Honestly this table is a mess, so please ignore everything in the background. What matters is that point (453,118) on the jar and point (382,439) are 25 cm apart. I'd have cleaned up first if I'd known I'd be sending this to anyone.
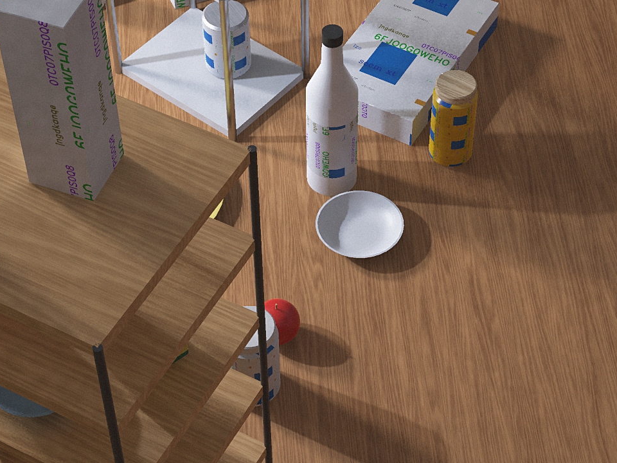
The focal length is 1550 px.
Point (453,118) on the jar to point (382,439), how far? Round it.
25 cm
